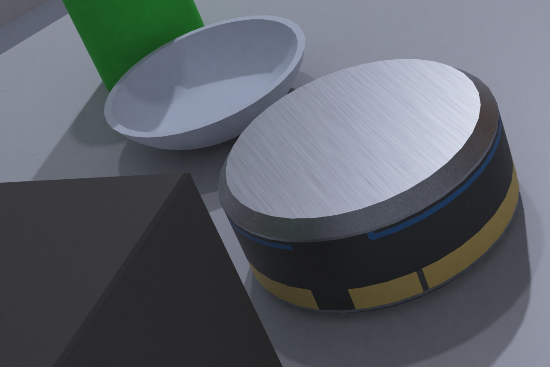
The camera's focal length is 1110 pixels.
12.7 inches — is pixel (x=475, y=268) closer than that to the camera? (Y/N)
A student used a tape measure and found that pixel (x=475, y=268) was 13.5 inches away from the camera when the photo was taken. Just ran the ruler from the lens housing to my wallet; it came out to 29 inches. N
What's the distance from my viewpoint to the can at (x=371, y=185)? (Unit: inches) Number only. 12.9
